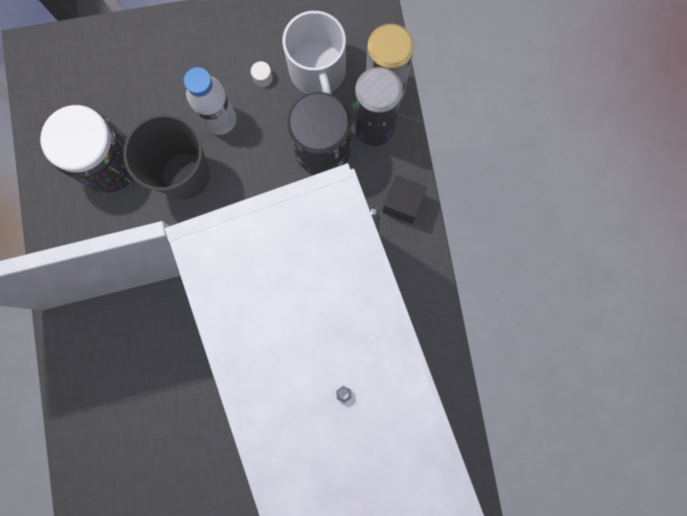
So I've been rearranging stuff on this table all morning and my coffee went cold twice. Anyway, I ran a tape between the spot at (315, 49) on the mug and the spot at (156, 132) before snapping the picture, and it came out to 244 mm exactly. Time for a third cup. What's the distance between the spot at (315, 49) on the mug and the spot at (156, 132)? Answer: 244 mm.
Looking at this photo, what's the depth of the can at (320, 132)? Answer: 724 mm.
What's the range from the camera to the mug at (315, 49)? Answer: 849 mm.
